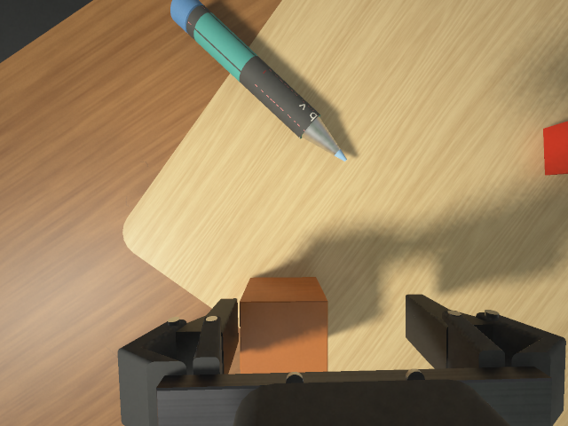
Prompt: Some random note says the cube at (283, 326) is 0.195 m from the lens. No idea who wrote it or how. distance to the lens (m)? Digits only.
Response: 0.119

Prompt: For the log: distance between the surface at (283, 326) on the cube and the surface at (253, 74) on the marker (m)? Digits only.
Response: 0.134

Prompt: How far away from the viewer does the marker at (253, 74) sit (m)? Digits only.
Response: 0.141

